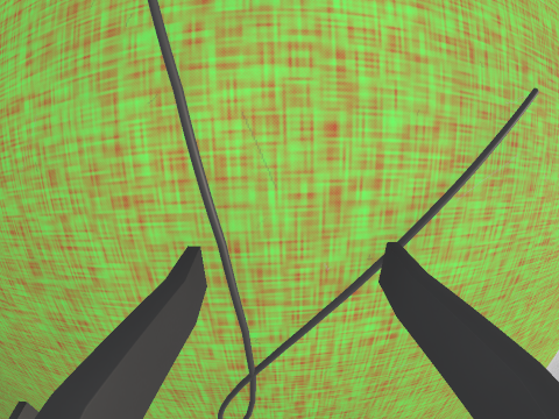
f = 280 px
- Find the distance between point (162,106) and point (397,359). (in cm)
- About 17.4 cm.
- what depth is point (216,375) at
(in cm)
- About 13.1 cm.
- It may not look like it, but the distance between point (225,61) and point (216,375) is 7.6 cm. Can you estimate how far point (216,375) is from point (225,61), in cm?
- 7.6 cm.
